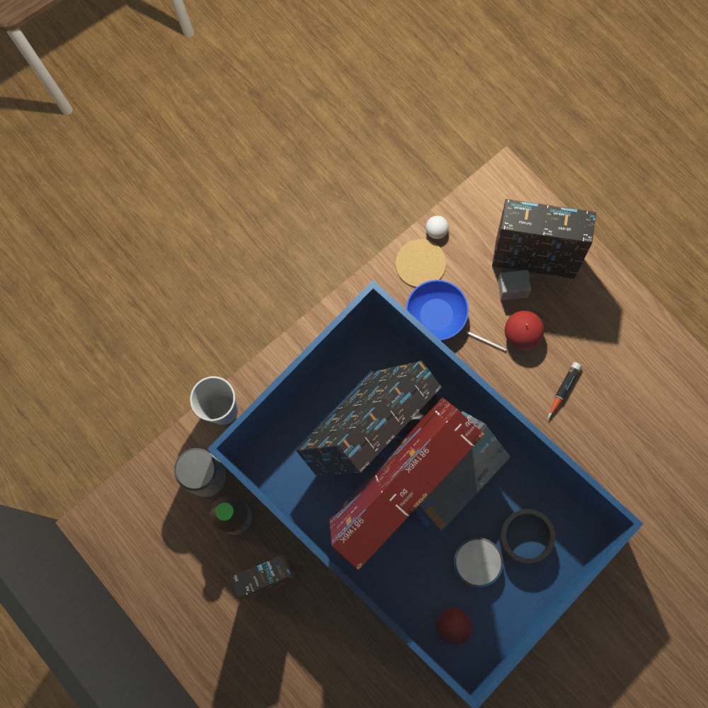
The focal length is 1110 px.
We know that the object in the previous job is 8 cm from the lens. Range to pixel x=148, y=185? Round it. Roughly 285 cm
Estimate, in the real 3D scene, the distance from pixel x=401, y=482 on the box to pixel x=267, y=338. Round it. Roughly 115 cm
